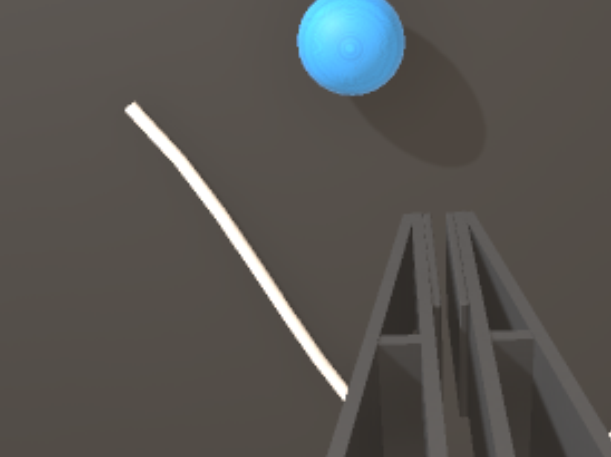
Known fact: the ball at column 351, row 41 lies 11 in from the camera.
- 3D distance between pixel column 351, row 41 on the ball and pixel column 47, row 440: 9 in
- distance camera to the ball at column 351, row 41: 11 in
